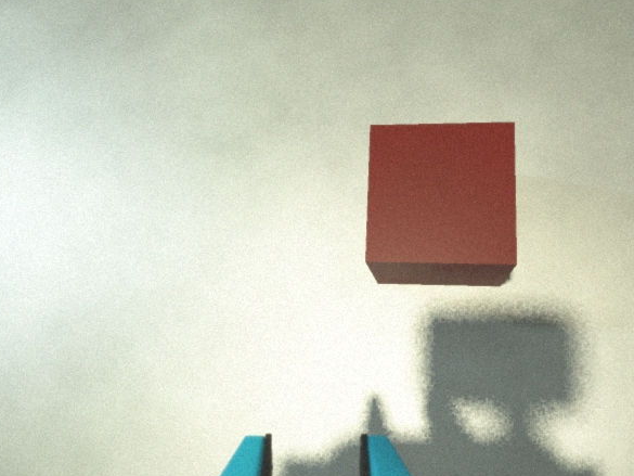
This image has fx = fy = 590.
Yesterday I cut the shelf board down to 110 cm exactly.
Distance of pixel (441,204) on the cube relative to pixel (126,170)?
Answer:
About 14.9 cm
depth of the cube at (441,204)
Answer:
About 18.9 cm
